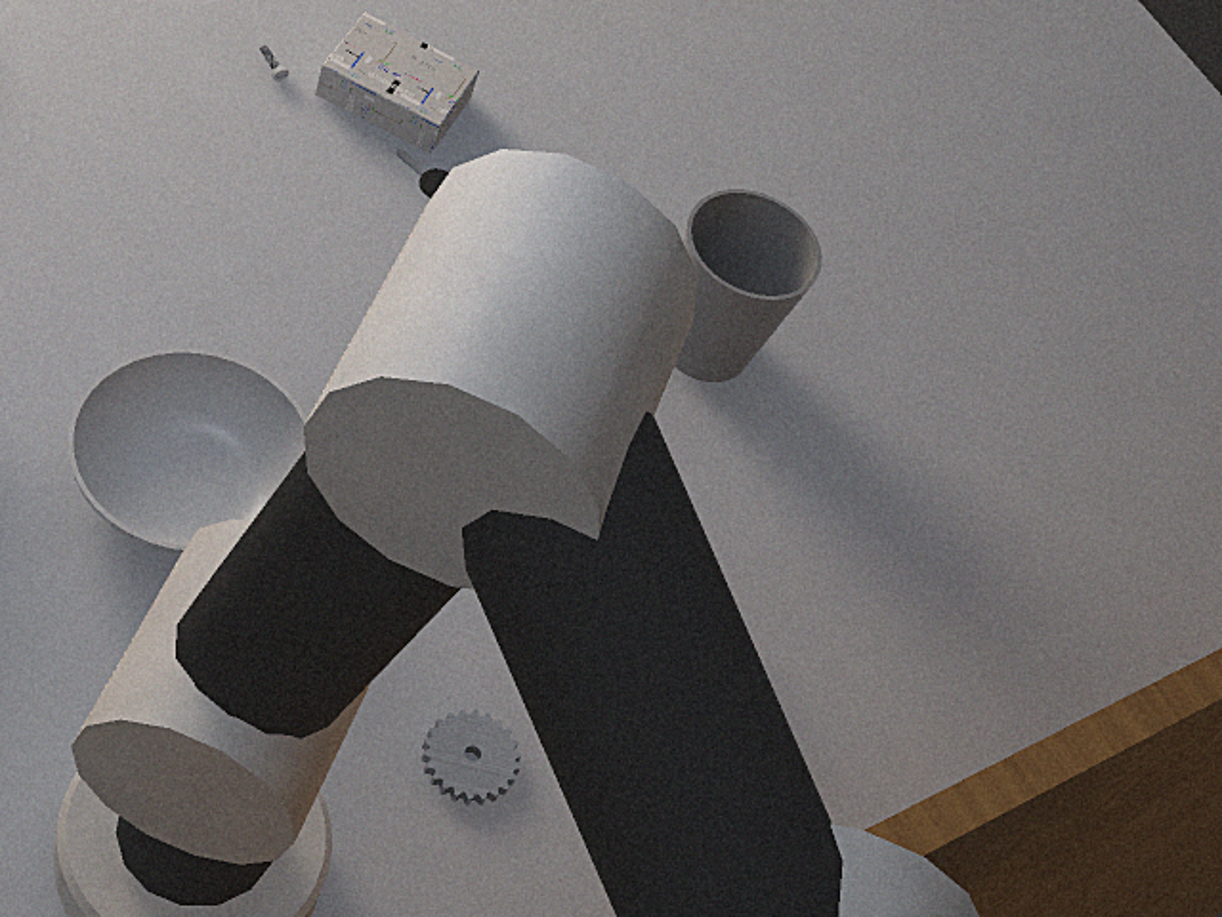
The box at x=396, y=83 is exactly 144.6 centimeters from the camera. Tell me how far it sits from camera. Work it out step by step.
Distance from the camera = 144.6 cm, as given
So the depth is 144.6 cm.
